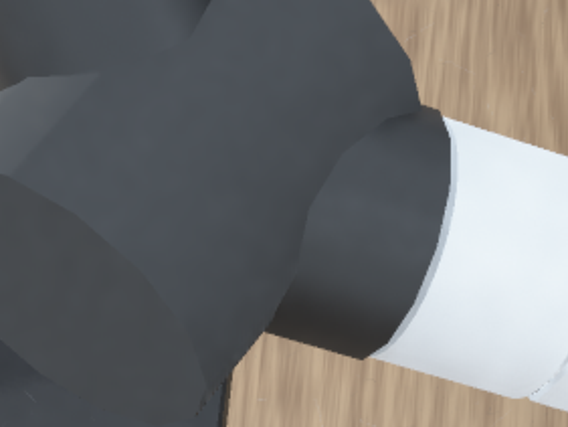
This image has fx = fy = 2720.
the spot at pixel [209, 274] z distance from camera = 72 centimetres
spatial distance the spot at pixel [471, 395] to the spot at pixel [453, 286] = 122 centimetres
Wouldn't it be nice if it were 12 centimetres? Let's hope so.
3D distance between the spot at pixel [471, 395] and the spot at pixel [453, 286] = 122 centimetres
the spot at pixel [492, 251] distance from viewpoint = 77 centimetres
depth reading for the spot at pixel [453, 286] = 77 centimetres
